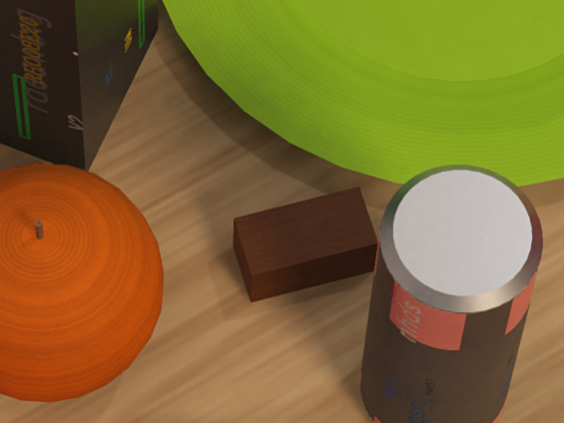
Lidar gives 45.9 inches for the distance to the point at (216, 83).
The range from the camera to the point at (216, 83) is 45.9 inches.
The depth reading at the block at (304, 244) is 44.4 inches.
